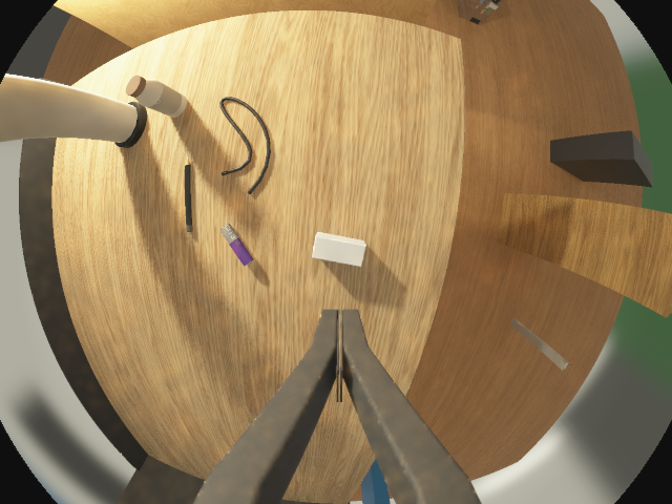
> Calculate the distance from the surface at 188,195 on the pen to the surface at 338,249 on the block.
I get 246 millimetres.
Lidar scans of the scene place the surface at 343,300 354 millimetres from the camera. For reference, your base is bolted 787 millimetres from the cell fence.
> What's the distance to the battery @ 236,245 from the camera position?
314 millimetres from the camera.
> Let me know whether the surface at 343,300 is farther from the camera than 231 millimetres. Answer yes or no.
Yes
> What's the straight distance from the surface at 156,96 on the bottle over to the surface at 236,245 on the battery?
Straight line: 257 millimetres.
